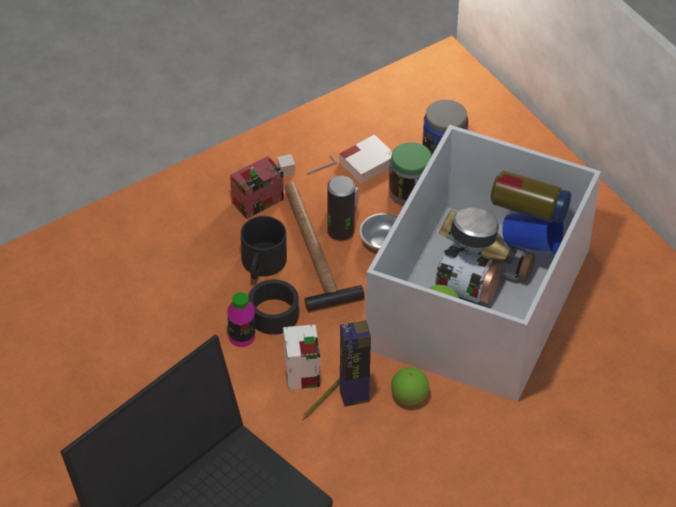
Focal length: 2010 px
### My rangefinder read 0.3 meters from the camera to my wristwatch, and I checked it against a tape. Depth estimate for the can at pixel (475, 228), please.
About 3.7 meters

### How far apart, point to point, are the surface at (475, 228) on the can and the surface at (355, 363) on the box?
About 0.3 meters

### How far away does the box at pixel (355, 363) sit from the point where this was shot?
About 3.5 meters

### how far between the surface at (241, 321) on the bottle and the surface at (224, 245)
About 0.3 meters

